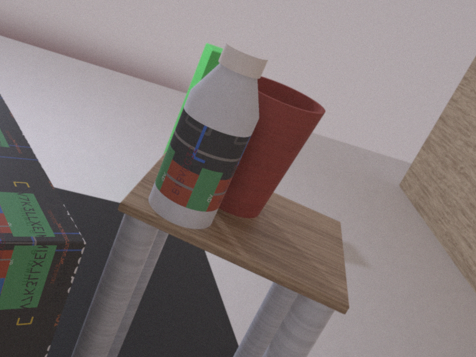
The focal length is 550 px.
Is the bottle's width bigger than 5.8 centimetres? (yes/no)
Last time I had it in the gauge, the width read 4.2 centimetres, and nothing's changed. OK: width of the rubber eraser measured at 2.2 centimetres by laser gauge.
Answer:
No
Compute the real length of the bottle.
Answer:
Roughly 11 centimetres
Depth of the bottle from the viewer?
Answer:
Roughly 30.6 centimetres
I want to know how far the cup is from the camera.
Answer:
Roughly 34.2 centimetres
